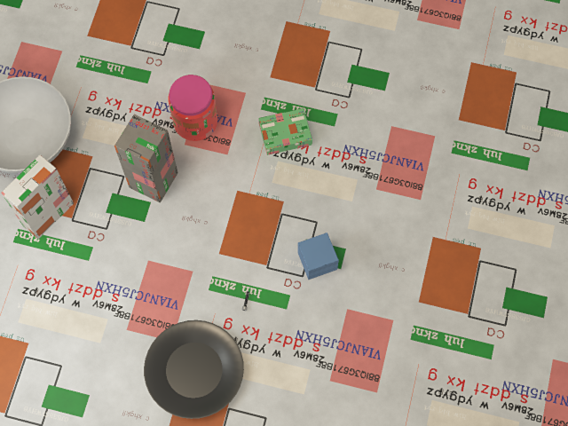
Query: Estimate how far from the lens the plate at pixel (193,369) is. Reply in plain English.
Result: Relative to the camera, the plate at pixel (193,369) sits at a depth of 1.97 m.
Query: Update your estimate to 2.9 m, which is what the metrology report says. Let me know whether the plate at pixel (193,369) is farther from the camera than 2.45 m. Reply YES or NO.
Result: YES
